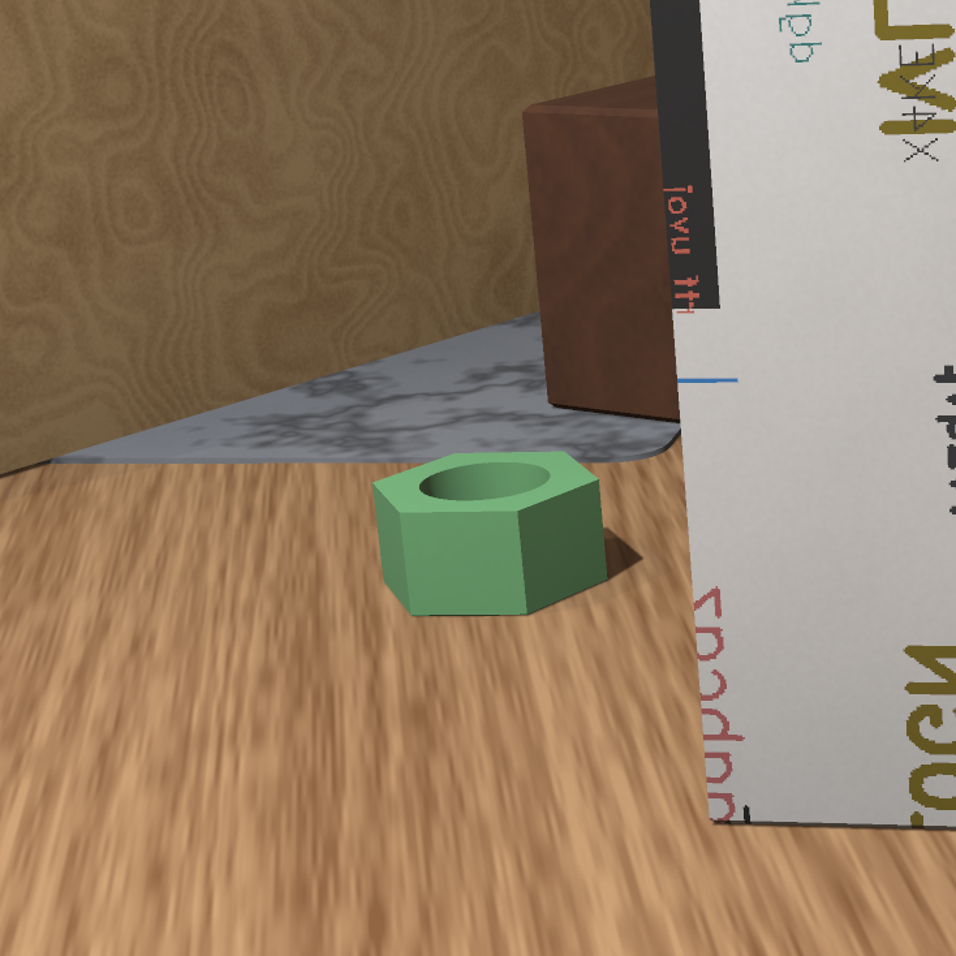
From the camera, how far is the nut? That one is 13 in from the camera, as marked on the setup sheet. 13 in
